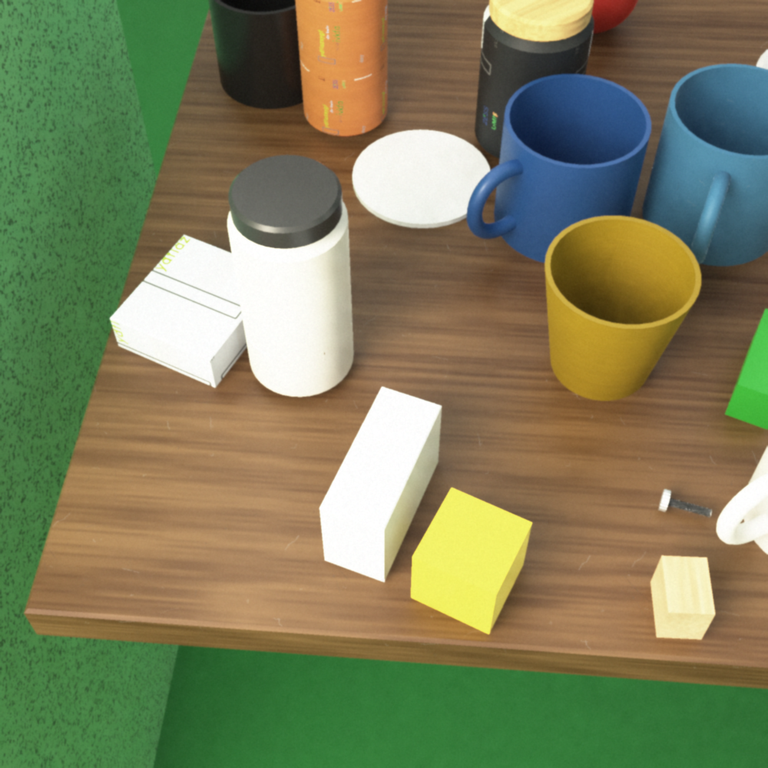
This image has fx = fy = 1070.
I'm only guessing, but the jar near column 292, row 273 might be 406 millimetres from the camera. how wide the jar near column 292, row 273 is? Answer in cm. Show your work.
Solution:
Depth: about 56.8 cm
Opposite edges: (236, 280), (350, 271)
Apparent size = sqrt((350 - 236)^2 + (280 - 271)^2) = 114 px
Actual size = depth * apparent size / focal length = 56.8 * 114 / 1070 = 6.1 cm
